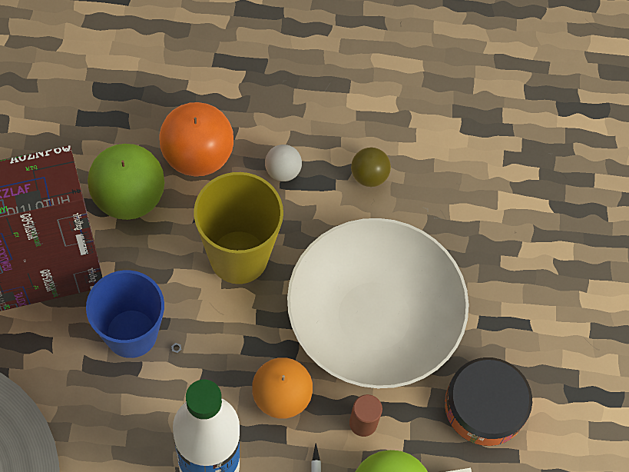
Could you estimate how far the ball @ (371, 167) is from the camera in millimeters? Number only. 1444
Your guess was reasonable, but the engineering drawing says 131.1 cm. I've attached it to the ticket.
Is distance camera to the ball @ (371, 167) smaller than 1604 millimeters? yes
